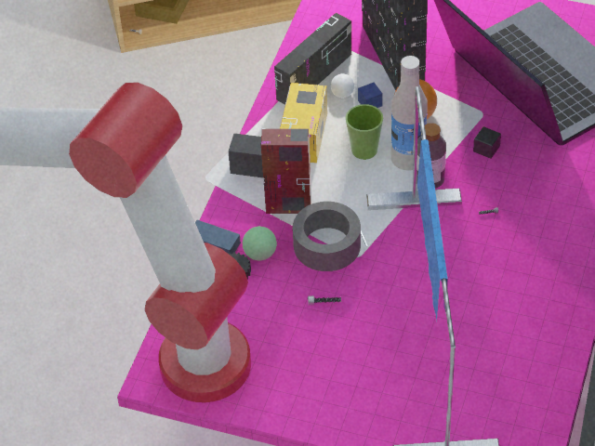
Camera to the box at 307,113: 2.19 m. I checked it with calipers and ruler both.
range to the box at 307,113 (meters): 2.19
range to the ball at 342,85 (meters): 2.26
